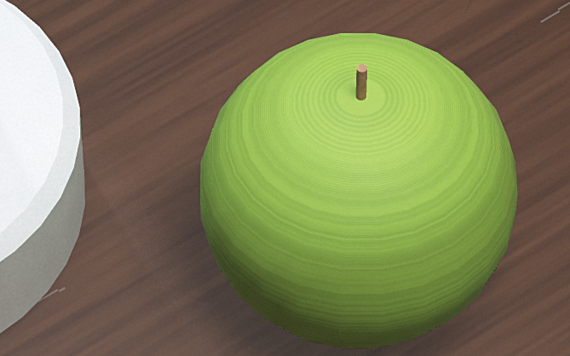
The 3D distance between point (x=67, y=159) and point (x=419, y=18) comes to 12 cm.
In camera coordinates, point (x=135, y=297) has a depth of 79.6 cm.
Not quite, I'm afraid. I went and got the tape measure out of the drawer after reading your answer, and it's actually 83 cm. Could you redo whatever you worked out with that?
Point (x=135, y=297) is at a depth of 83 cm.
